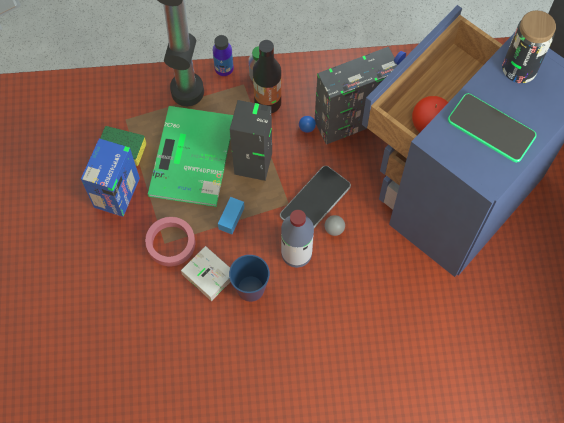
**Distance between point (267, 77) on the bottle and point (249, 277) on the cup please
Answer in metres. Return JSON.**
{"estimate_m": 0.41}

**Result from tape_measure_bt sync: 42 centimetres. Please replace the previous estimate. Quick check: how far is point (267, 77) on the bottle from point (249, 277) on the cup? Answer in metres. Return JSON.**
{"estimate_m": 0.42}

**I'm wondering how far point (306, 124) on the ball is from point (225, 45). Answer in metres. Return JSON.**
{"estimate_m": 0.25}

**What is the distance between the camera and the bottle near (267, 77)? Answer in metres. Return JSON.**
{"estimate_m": 2.04}

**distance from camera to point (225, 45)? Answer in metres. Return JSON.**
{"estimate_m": 2.12}

